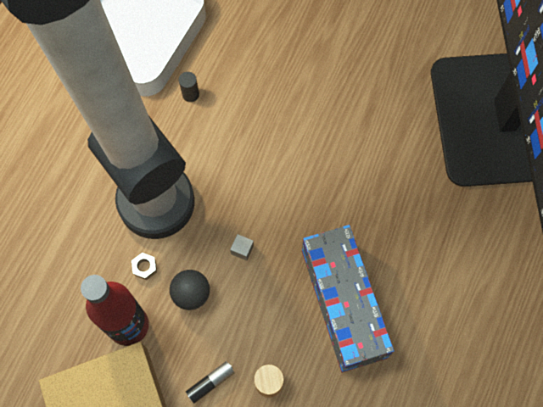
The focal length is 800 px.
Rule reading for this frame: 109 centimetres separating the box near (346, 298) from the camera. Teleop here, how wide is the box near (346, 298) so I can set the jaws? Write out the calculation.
Depth ≈ 109.0 cm, as given
Edge pixels: (320, 306), (372, 289)
Apparent size = sqrt((372 - 320)^2 + (306 - 289)^2) = 55 px
Actual size = depth * apparent size / focal length = 109.0 * 55 / 800 = 7.5 cm
